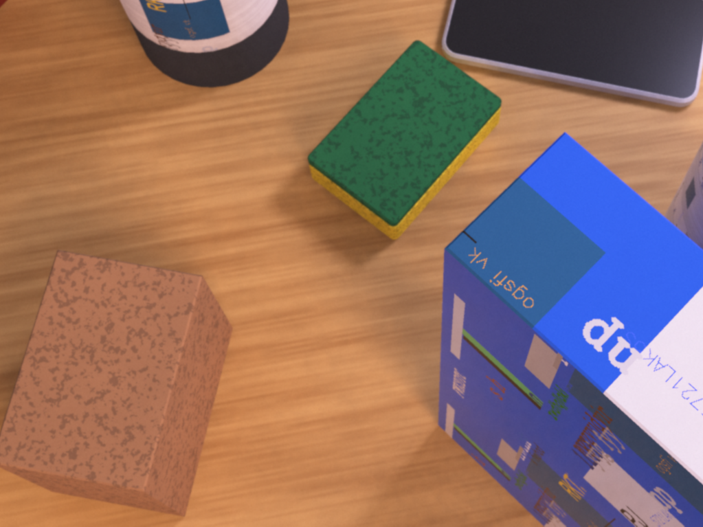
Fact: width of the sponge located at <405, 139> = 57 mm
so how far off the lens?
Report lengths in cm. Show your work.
True size = 5.7 cm (from the question)
Edges: (360, 98), (450, 177)
Size in pixels = √((450 − 360)² + (177 − 98)²) = 120 px
Focal length ≈ 1160 px
Distance from the camera = focal length × true size ÷ size in pixels = 1160 × 5.7 ÷ 120 = 55.1 cm
